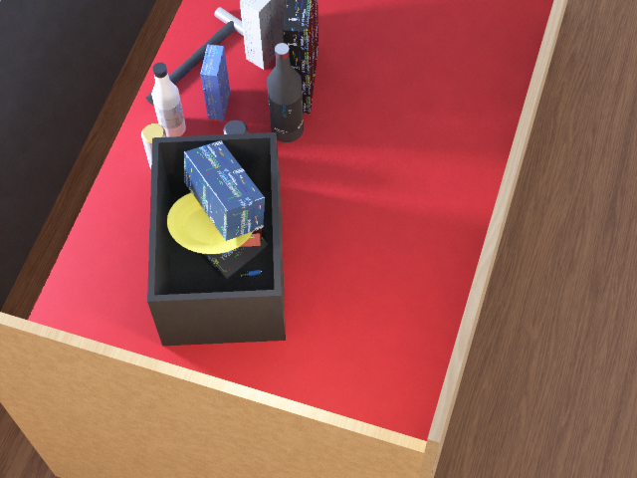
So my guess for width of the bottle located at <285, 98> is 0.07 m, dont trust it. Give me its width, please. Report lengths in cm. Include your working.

Distance ≈ 248.2 cm
Edges: (268, 93), (301, 91)
Apparent size = √((301 - 268)² + (93 - 91)²) = 33 px
Focal length ≈ 1130 px
True size = distance × apparent size / focal length = 248.2 × 33 / 1130 = 7.2 cm
